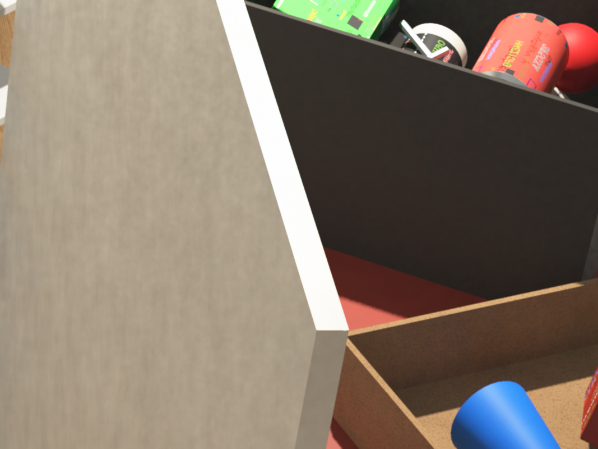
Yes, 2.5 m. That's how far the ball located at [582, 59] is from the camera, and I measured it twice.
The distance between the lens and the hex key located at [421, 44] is 2.5 m.
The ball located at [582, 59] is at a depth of 2.5 m.
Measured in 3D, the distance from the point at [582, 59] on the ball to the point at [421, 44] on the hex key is 0.15 m.
